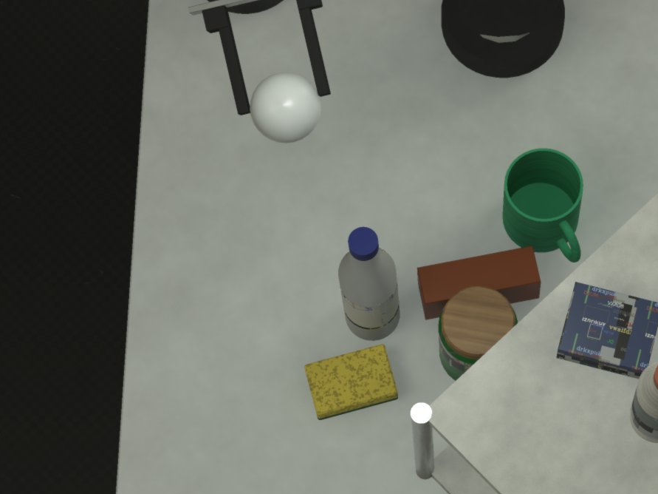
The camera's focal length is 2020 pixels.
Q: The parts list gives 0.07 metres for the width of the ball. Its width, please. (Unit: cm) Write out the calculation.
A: Real span = 7.0 cm, as given
So the width is 7.0 cm.
